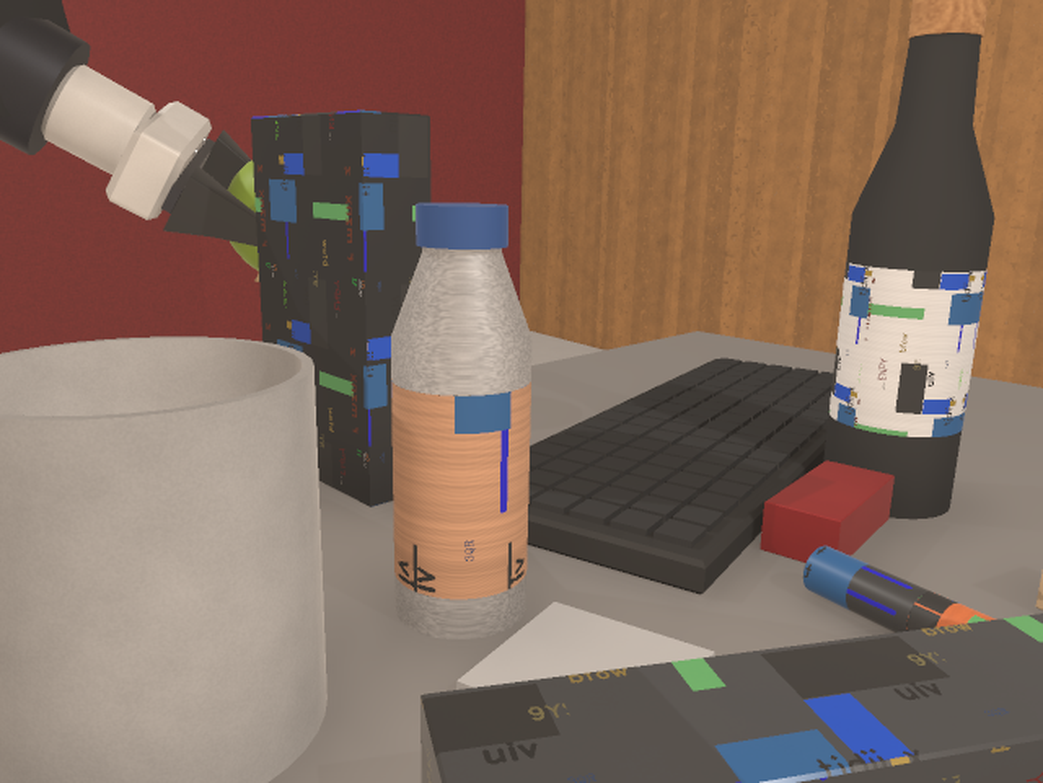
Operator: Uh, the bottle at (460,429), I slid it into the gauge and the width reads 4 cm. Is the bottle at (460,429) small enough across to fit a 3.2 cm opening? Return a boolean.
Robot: false
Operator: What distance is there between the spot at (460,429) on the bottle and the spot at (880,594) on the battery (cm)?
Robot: about 13.8 cm
